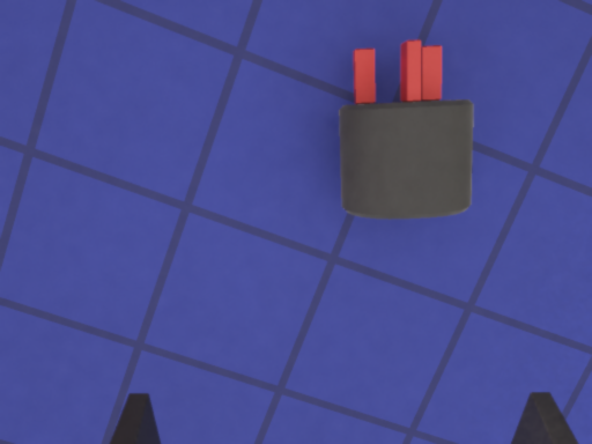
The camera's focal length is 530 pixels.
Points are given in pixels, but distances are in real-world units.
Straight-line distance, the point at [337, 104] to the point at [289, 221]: 4.4 centimeters.
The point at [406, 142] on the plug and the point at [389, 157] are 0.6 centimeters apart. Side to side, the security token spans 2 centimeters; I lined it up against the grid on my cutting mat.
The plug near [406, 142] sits 14.2 centimeters from the camera.
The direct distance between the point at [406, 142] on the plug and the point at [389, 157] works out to 0.6 centimeters.
